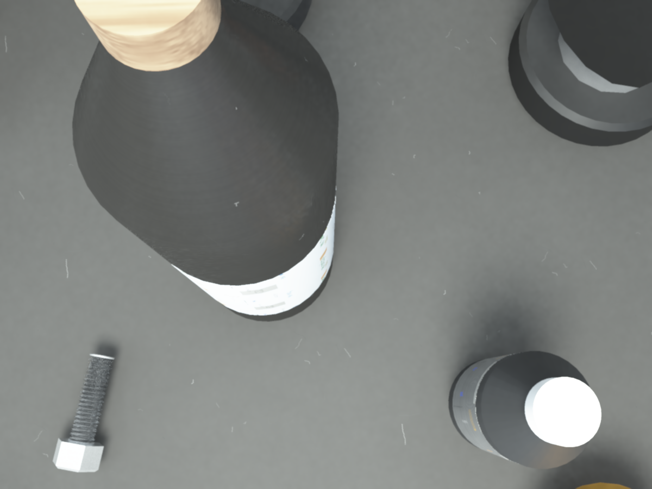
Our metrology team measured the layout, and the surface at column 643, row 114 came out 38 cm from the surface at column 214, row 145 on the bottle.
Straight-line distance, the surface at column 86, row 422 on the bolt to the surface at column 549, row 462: 29.3 cm.
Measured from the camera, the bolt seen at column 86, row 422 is 44.1 cm away.
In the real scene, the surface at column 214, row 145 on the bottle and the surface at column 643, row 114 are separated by 38 cm, point to point.
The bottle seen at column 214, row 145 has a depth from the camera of 19.4 cm.
